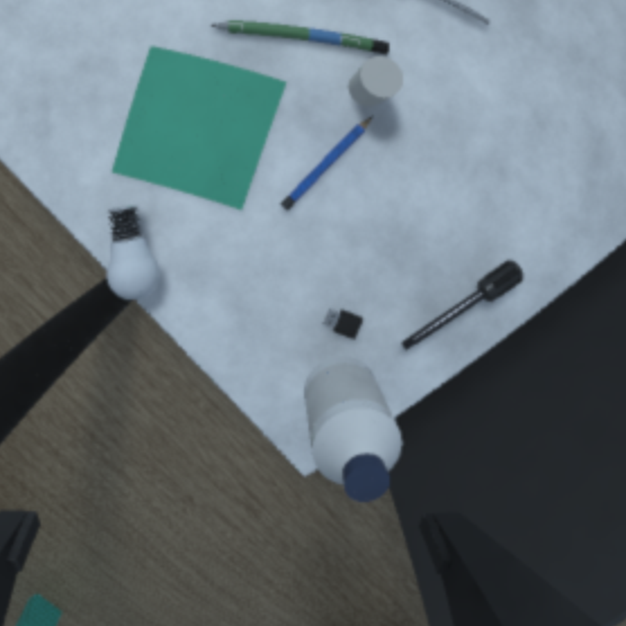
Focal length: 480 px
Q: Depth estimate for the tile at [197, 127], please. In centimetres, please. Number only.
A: 34.1
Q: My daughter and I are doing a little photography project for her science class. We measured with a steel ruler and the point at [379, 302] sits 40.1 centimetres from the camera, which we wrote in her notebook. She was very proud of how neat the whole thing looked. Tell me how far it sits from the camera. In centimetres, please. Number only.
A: 40.1
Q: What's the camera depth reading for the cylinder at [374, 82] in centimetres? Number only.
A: 30.4
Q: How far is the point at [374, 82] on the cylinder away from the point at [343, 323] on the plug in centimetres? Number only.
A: 19
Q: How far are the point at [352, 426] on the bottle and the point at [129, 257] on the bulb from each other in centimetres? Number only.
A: 20.2
